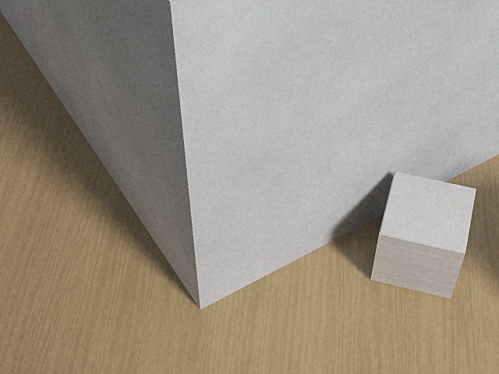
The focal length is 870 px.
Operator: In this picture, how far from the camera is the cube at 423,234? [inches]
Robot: 18.5
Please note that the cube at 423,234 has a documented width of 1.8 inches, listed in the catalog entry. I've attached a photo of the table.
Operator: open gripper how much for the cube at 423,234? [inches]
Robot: 1.8
